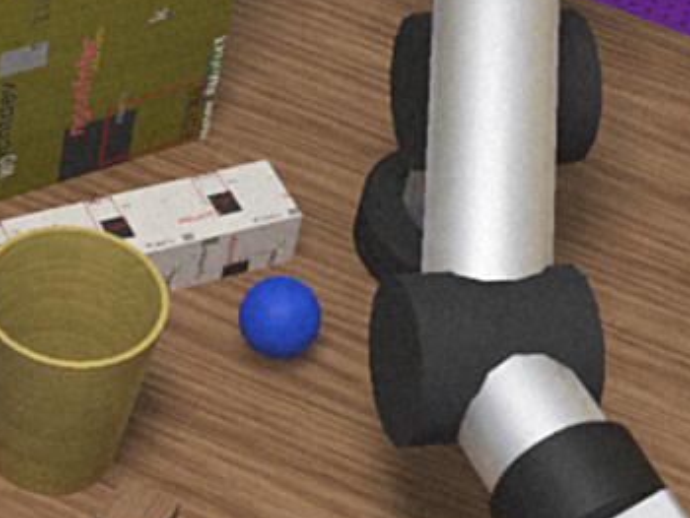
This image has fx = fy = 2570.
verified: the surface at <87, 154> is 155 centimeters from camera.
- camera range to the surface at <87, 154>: 155 centimeters
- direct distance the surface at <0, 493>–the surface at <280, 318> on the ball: 19 centimeters
